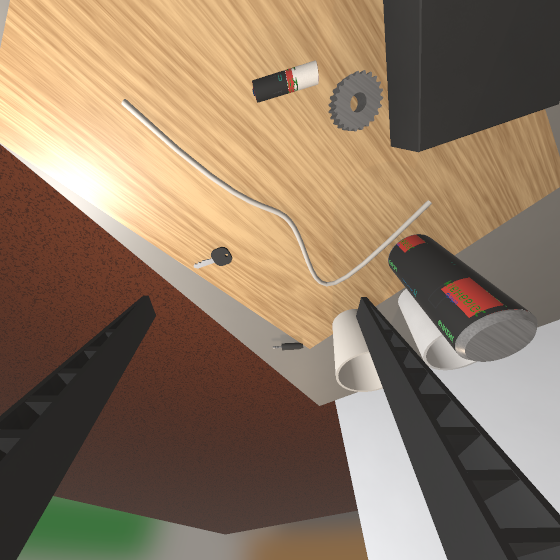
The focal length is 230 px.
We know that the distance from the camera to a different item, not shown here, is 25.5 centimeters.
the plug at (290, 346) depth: 35.3 centimeters
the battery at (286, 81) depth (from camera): 17.4 centimeters
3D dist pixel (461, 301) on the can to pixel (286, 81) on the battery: 21.2 centimeters
